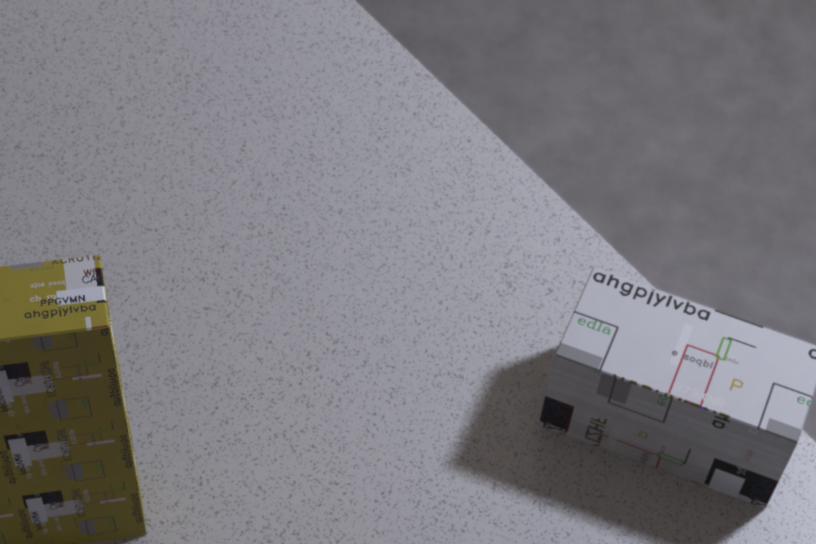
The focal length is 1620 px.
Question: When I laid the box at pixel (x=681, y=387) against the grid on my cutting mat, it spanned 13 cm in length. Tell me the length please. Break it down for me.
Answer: Real span ~ 13.0 cm, as given
No estimate is needed, so the answer is 13.0 cm.
